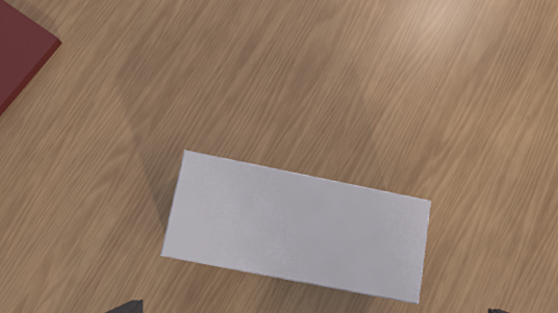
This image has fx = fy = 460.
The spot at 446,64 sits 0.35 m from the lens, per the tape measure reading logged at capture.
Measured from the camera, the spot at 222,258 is 0.241 m away.
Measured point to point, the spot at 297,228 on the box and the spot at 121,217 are 0.123 m apart.
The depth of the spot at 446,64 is 0.35 m.
